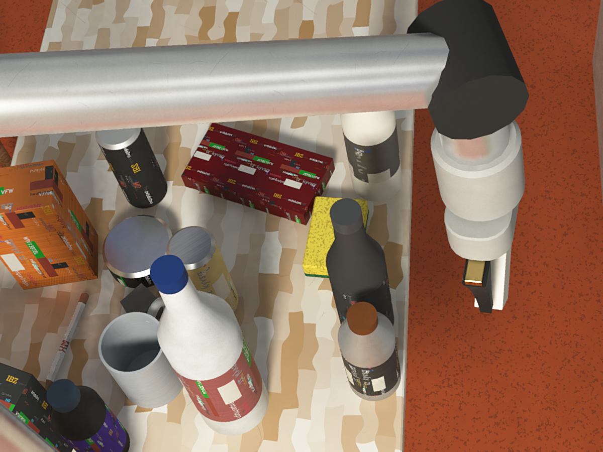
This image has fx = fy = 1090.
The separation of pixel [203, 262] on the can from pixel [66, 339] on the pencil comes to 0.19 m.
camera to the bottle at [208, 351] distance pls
The z-distance from the camera to the bottle at [208, 351] is 0.857 m.

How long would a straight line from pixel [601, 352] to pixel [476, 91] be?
The 3D distance between pixel [601, 352] and pixel [476, 91] comes to 1.417 m.

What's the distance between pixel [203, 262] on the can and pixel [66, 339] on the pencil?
Going straight from pixel [203, 262] on the can to pixel [66, 339] on the pencil covers 0.19 m.

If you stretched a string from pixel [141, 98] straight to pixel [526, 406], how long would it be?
Between pixel [141, 98] and pixel [526, 406], the distance is 1.442 m.

